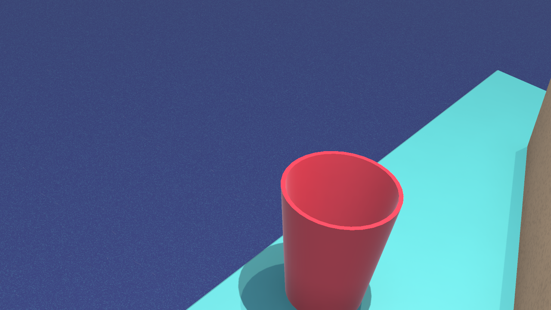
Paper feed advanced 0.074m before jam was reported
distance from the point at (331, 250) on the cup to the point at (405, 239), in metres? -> 0.143
